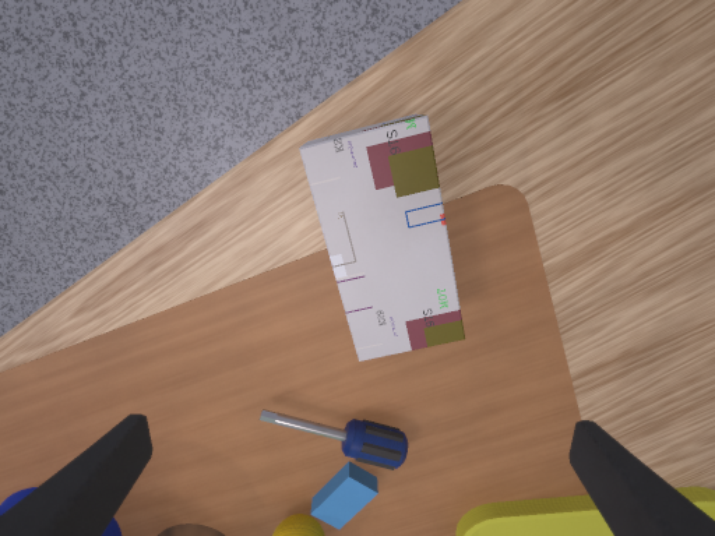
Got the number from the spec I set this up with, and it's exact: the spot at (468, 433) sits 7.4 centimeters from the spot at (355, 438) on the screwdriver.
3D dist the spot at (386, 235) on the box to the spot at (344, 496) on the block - 17.9 centimeters.
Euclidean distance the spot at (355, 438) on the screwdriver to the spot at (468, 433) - 7.4 centimeters.
